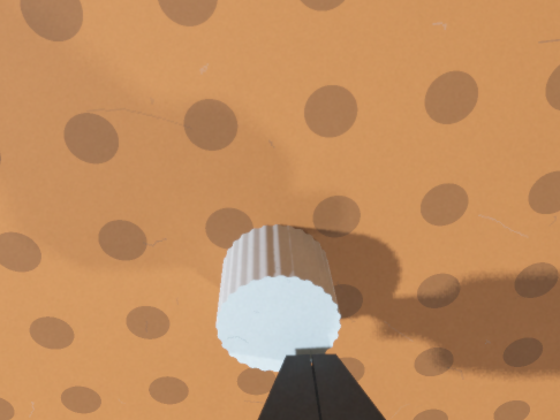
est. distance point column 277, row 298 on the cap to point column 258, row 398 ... 7.4cm.
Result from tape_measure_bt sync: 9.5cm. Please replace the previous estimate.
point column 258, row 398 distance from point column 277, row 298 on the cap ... 9.5cm.
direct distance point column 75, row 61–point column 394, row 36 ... 10.4cm.
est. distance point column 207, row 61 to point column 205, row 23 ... 1.2cm.
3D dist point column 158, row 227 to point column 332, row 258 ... 7.1cm.
